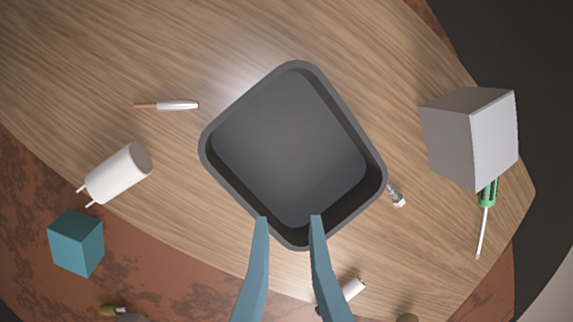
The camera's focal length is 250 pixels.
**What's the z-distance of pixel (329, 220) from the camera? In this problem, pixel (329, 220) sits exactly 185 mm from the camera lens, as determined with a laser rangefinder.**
You said it's 185 mm.

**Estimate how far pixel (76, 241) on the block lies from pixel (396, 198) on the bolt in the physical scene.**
It comes to 267 mm.

